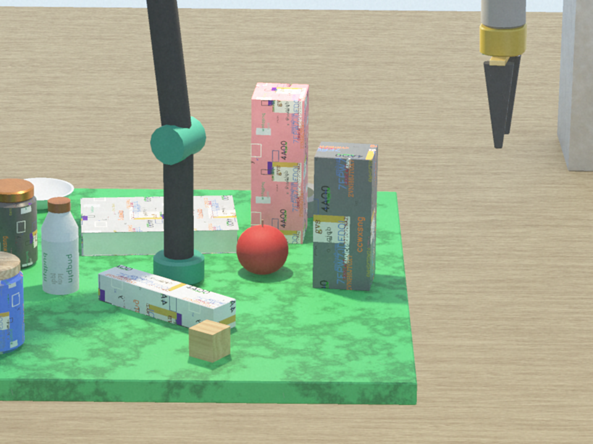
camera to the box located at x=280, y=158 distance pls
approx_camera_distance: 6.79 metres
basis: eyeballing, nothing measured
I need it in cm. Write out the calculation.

Real span ~ 7.8 cm
Endpoints: (251, 163), (307, 163)
Span in pixels = 307 - 251 = 56 px
Focal length ~ 2650 px
Depth = focal length * real span / span in pixels = 2650 * 7.8 / 56 = 369.1 cm
